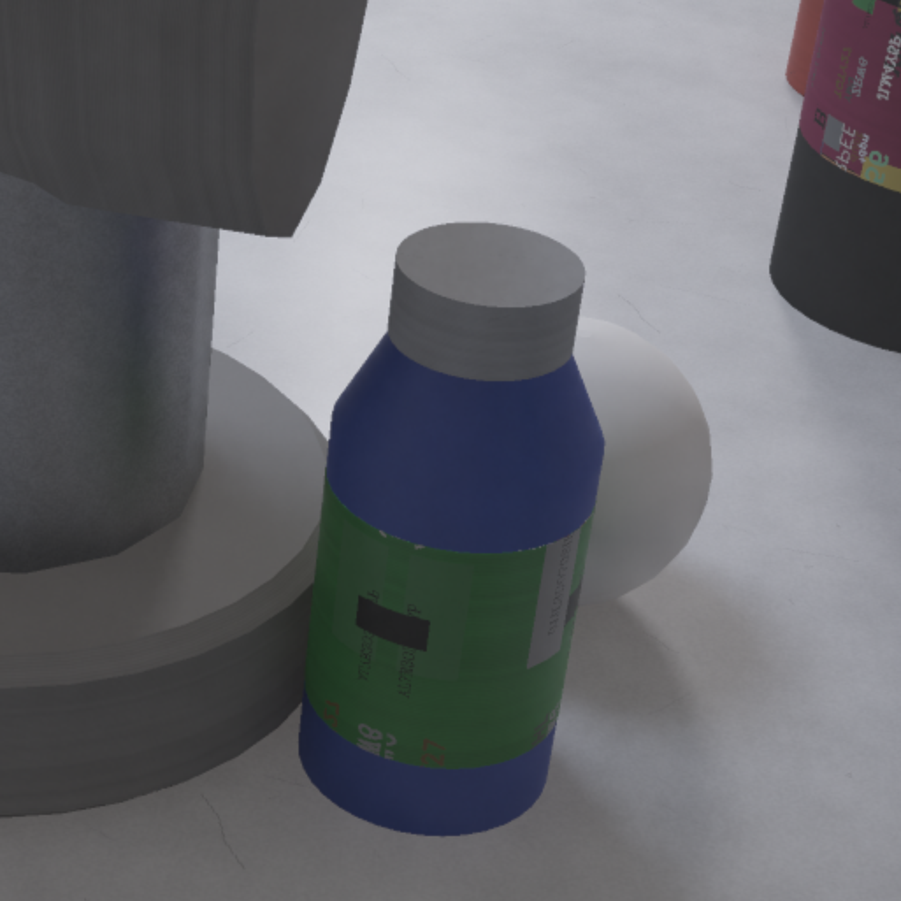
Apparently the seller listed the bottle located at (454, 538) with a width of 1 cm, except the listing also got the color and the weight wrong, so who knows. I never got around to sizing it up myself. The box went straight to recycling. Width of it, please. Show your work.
Distance from the camera ≈ 38.6 cm
Edges: (321, 506), (586, 550)
Apparent size = sqrt((586 - 321)^2 + (550 - 506)^2) = 269 px
Focal length ≈ 2350 px
True size = distance from the camera * apparent size / focal length = 38.6 * 269 / 2350 = 4.4 cm
